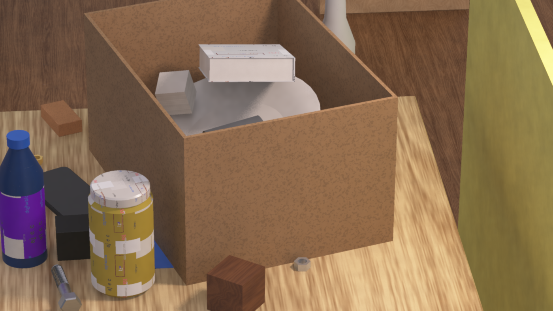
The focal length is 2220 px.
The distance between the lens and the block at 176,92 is 308 centimeters.
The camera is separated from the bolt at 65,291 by 286 centimeters.
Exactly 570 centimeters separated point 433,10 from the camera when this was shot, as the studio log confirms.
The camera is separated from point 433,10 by 570 centimeters.
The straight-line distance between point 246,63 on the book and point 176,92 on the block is 14 centimeters.
